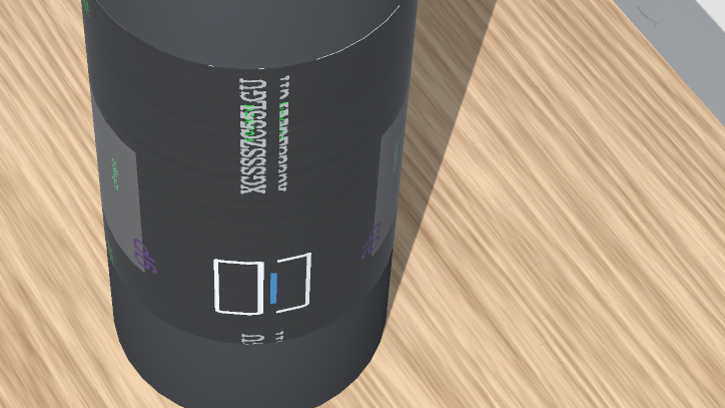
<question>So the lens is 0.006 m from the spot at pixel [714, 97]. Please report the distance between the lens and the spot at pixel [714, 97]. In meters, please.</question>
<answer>It looks closer to 0.992 m, so I'd double-check that 0.006 m.</answer>
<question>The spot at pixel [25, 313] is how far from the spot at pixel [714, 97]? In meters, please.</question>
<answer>0.492 m</answer>
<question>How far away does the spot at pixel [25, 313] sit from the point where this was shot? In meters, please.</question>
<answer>0.581 m</answer>
